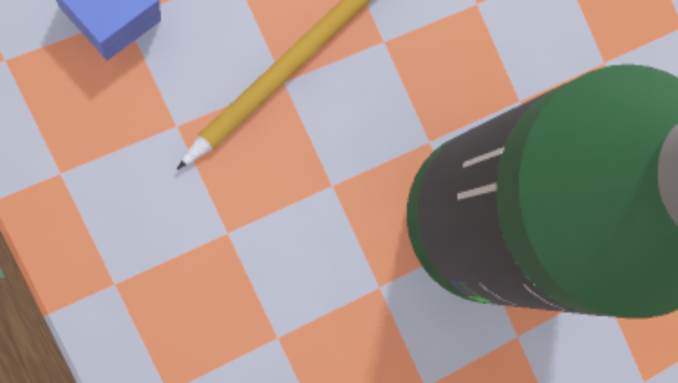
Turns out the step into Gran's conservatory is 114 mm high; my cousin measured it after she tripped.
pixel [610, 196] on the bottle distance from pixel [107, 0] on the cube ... 169 mm
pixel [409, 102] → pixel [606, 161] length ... 130 mm
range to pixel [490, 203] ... 217 mm
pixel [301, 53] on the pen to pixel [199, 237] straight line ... 73 mm
